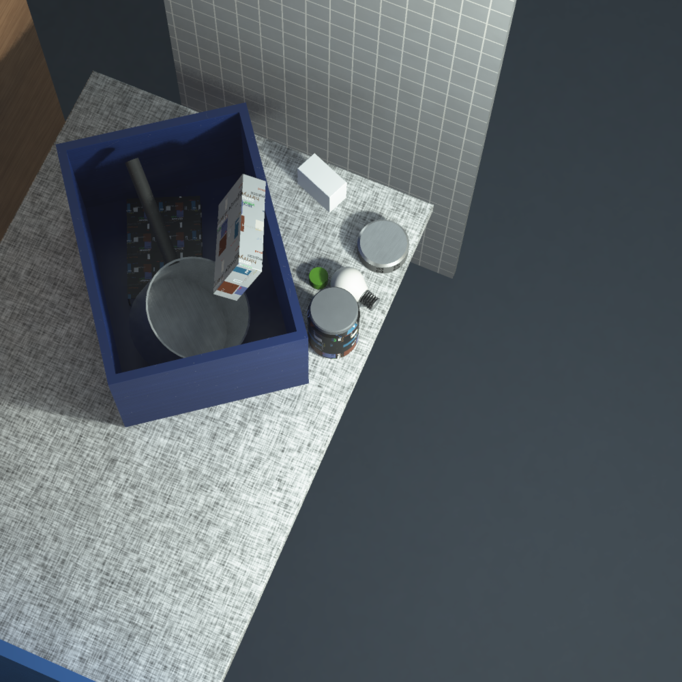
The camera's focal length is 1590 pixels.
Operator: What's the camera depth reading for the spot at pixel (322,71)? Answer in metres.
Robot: 2.98 m
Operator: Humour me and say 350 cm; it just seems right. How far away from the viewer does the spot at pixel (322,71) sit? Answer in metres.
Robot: 2.98 m
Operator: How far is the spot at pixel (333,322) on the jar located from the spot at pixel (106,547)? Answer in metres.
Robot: 0.49 m
